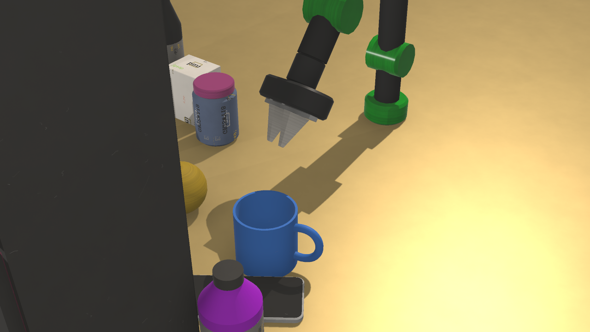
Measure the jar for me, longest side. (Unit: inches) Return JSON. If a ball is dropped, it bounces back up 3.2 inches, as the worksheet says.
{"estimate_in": 4.5}
